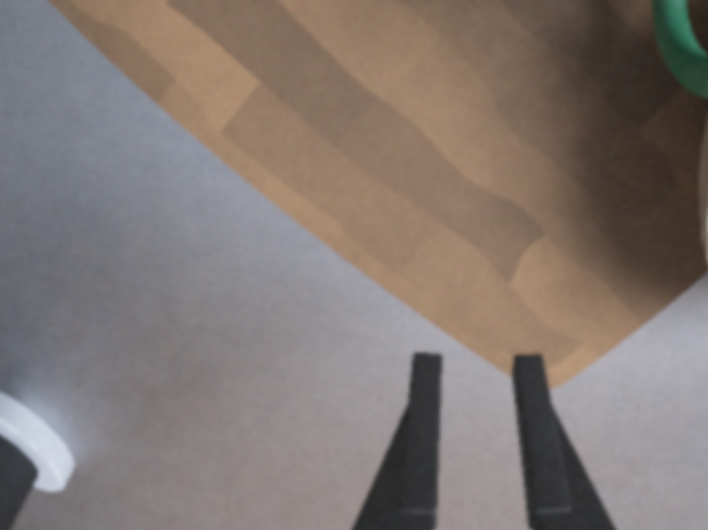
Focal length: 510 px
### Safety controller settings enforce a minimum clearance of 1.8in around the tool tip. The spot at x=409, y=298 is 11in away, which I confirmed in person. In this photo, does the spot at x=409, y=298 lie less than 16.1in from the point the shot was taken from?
Yes

